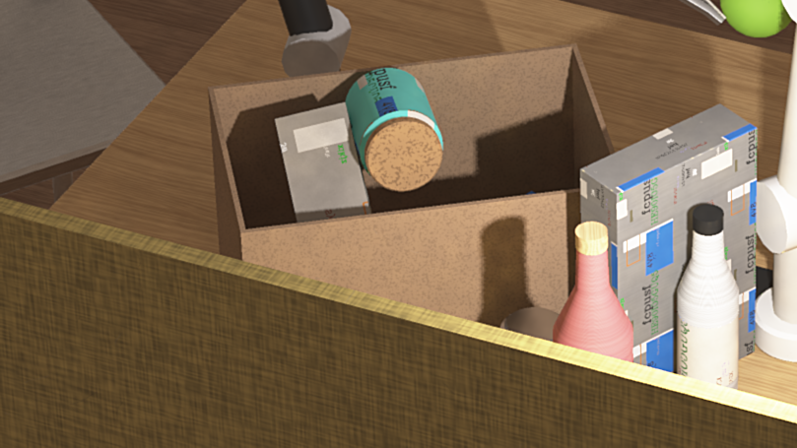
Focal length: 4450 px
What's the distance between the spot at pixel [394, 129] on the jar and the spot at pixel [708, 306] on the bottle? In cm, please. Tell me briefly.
roughly 36 centimetres
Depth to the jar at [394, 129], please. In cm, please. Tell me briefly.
440 centimetres, roughly.
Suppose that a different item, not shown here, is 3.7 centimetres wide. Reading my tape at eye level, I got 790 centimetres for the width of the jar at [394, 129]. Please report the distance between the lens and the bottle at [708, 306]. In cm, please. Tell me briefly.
Around 431 centimetres.
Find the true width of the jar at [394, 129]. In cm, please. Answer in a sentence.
I think there's been a mix-up: it looks like 8 centimetres, not 790 centimetres.
